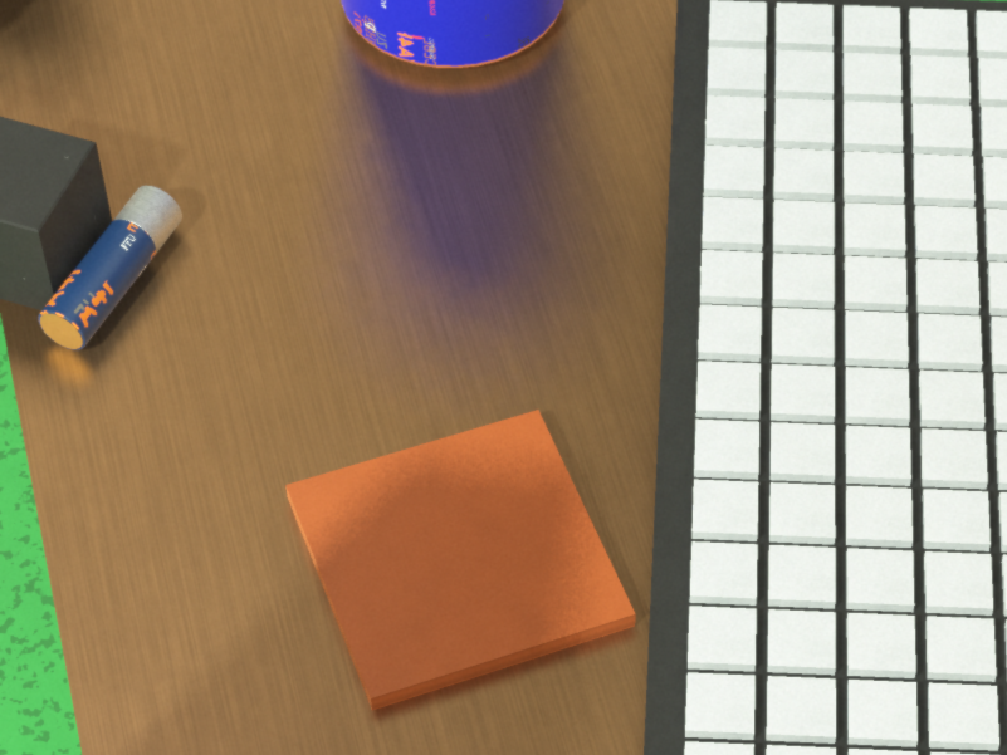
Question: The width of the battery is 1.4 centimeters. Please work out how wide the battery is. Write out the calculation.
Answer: True size = 1.4 cm (your figure)
No estimate is needed, so the answer is 1.4 cm.
